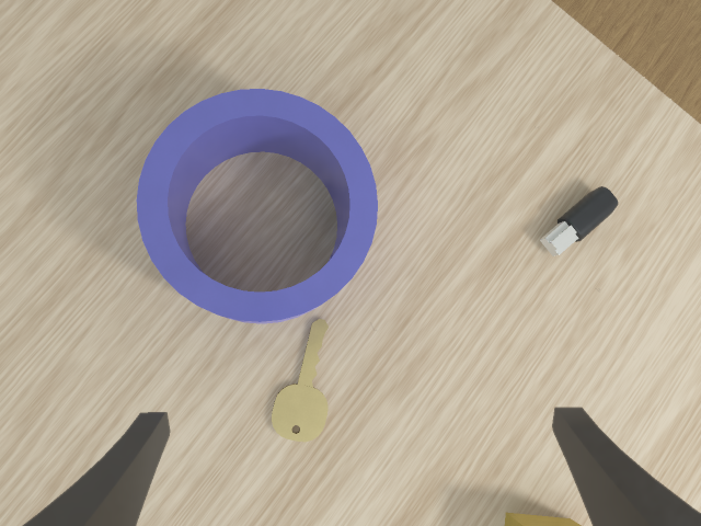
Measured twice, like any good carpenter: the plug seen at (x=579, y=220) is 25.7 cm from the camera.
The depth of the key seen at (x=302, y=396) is 23.9 cm.
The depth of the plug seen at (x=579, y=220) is 25.7 cm.
